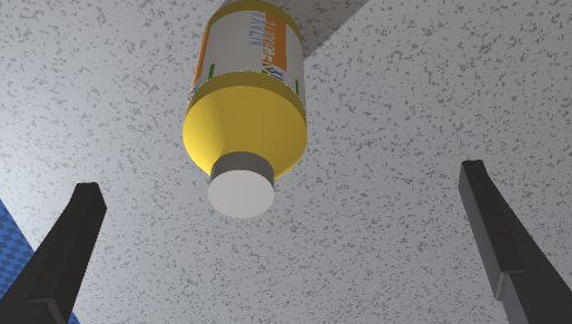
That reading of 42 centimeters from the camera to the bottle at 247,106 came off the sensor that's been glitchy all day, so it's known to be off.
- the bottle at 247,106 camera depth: 28 centimeters
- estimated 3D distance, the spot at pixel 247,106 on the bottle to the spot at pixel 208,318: 33 centimeters
